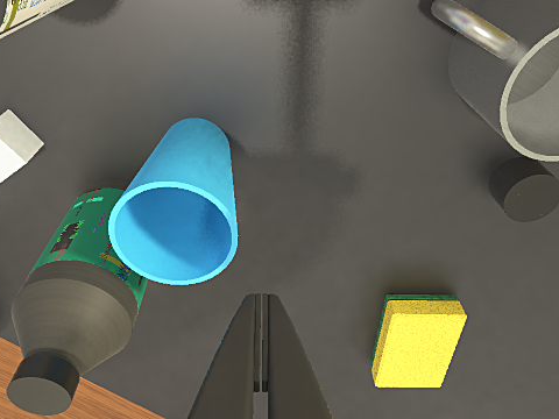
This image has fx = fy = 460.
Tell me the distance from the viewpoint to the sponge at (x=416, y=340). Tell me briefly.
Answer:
The camera is separated from the sponge at (x=416, y=340) by 40 cm.
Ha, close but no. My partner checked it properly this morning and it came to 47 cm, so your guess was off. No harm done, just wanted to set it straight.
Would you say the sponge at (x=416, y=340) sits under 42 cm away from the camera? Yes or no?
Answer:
no
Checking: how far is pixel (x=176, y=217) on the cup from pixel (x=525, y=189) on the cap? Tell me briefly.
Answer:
Going straight from pixel (x=176, y=217) on the cup to pixel (x=525, y=189) on the cap covers 27 cm.
